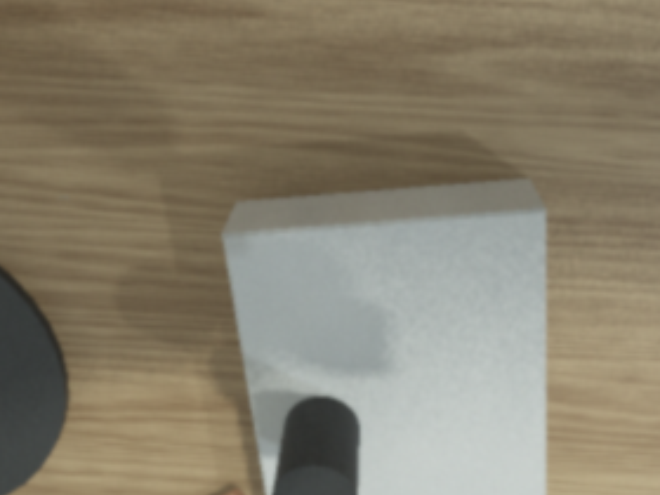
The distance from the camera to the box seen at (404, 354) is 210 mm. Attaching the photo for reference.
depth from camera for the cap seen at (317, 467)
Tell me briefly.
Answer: 187 mm from the camera.
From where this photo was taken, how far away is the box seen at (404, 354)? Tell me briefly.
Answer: It's 210 mm, as stated.
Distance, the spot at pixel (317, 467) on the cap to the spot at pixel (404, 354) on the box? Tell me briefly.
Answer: I get 37 mm.
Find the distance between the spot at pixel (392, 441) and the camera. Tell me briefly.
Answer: That's 218 mm.
